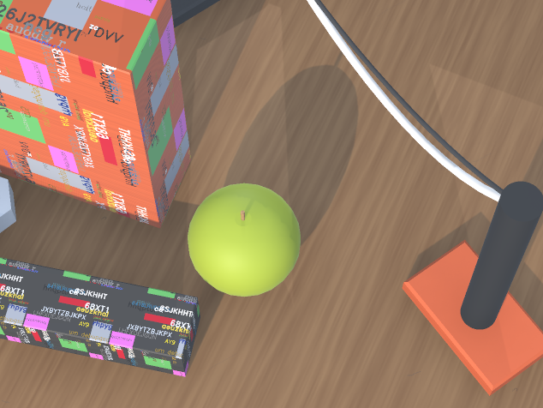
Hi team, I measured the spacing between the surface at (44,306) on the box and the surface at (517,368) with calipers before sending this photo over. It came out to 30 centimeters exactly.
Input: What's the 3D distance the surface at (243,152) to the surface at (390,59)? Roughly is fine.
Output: Approx. 13 centimeters
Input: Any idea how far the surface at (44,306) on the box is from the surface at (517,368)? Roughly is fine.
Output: 30 centimeters
